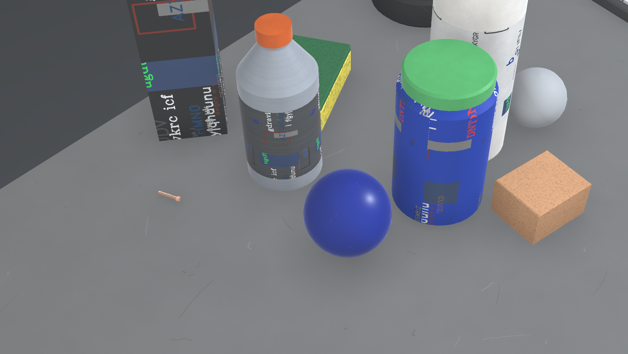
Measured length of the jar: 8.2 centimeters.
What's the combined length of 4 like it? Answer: 32.8 centimeters
